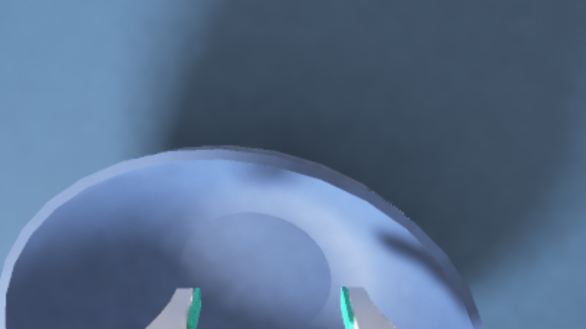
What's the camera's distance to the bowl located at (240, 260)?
19.7 cm
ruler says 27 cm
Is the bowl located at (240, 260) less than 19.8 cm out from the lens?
No
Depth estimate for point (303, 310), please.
28.2 cm
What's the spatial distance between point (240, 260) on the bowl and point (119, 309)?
7.7 cm
